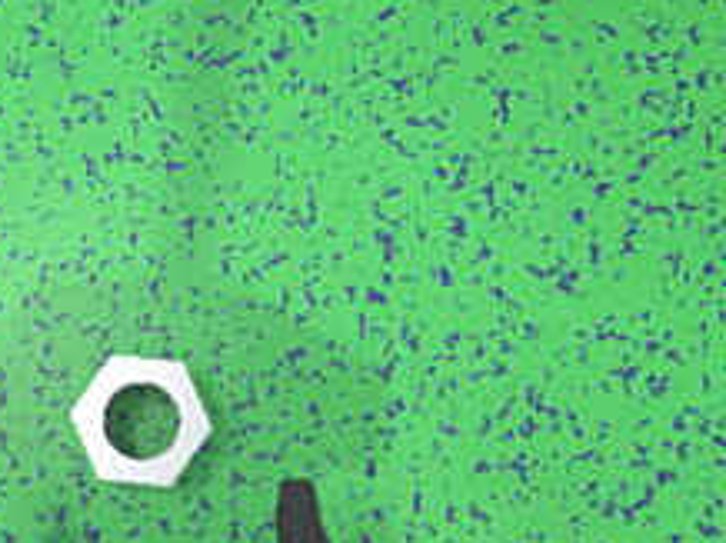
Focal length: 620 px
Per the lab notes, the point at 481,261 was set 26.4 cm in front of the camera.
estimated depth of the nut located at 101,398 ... 19.6 cm
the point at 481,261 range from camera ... 26.4 cm
